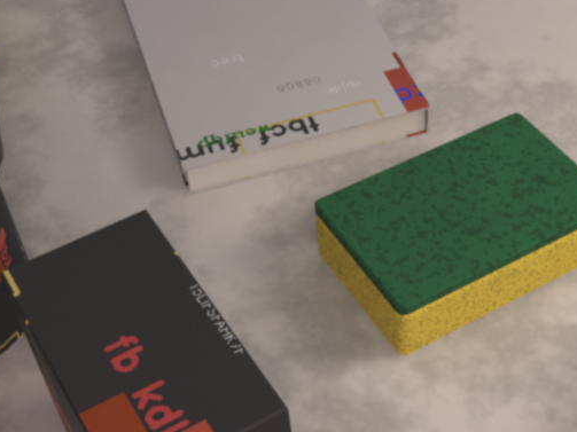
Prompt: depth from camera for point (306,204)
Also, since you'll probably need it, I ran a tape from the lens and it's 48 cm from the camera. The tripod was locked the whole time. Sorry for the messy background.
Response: 48 cm

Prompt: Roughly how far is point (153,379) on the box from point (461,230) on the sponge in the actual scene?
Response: 16.4 cm

